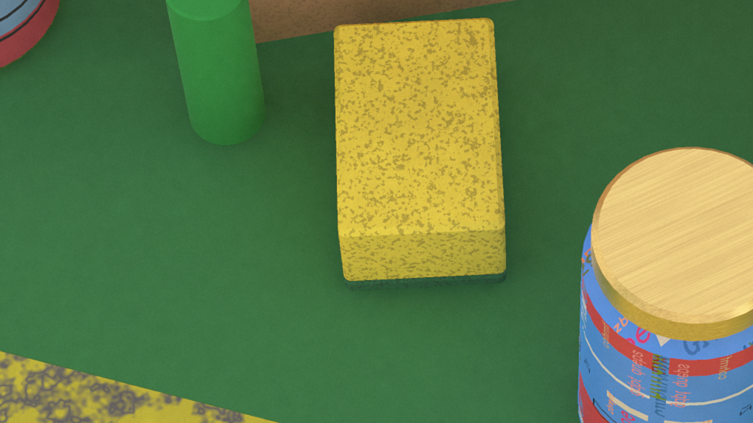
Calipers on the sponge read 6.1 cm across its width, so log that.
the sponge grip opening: 6.1 cm
